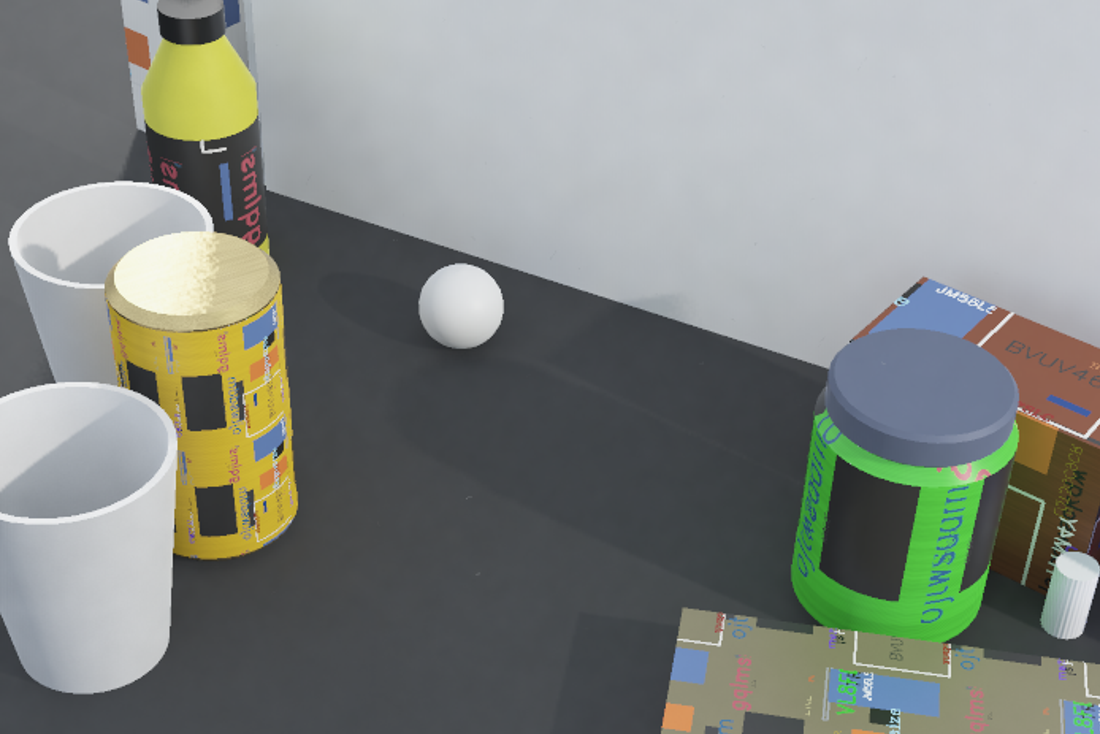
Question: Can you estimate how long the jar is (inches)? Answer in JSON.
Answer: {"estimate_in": 4.7}

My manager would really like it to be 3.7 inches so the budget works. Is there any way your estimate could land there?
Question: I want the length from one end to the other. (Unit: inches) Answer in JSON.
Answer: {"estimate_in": 4.7}

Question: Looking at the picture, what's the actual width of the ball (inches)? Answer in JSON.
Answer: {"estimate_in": 1.5}

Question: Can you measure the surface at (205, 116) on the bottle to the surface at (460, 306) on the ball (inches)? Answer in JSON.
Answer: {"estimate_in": 5.8}

